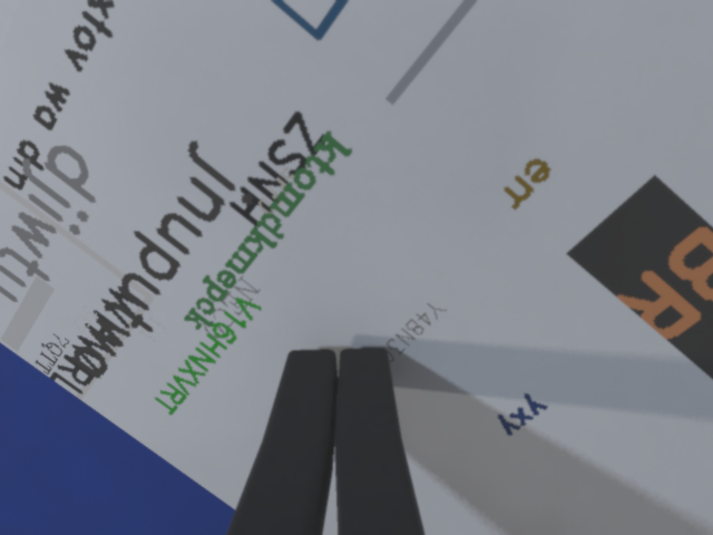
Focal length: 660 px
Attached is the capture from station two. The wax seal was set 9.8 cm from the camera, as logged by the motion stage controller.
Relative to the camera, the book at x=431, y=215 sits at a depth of 11.4 cm.
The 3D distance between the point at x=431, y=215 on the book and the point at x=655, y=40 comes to 4.3 cm.
